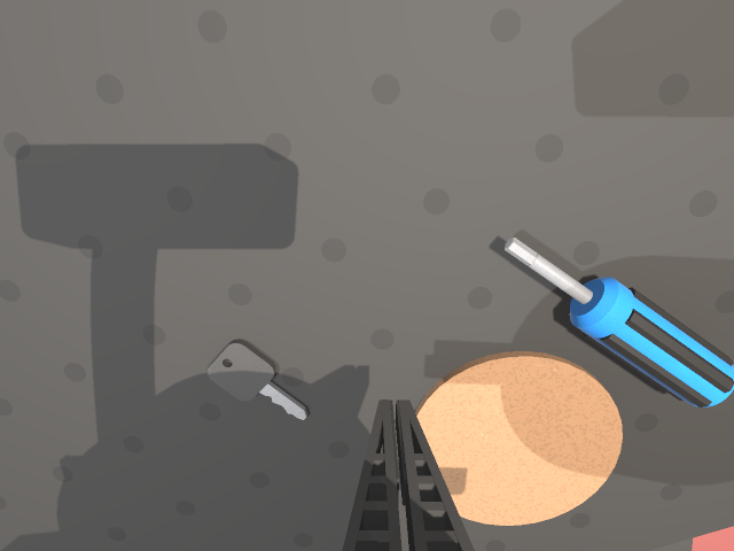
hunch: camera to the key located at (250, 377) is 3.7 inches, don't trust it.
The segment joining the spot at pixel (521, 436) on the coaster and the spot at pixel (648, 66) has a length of 5.6 inches.
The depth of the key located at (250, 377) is 7.4 inches.
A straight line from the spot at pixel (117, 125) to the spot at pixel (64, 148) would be 0.8 inches long.
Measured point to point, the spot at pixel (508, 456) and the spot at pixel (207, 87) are 7.2 inches apart.
